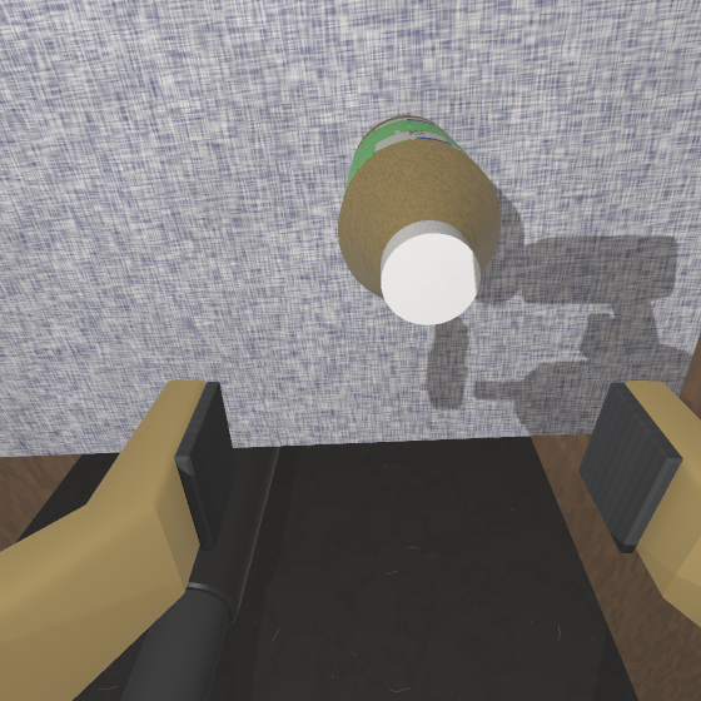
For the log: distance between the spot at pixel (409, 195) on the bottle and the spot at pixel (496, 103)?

145 millimetres

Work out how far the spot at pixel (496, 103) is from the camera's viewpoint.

260 millimetres

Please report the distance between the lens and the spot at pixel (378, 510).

704 millimetres

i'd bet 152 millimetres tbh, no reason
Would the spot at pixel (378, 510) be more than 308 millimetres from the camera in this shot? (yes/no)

yes

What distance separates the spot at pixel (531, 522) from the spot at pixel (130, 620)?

690 millimetres

